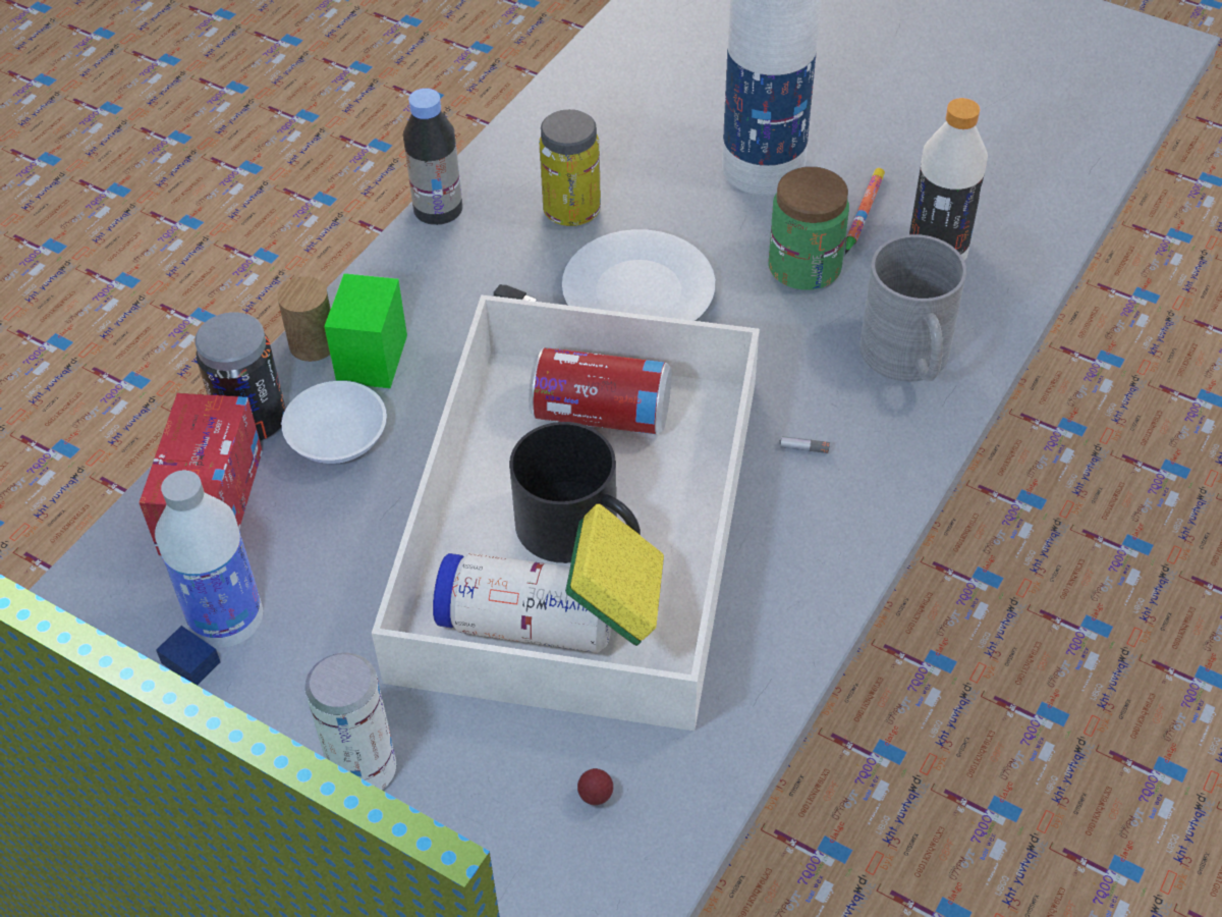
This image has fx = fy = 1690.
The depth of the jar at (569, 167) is 1.67m.
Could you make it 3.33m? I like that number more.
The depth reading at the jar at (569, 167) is 1.67m.
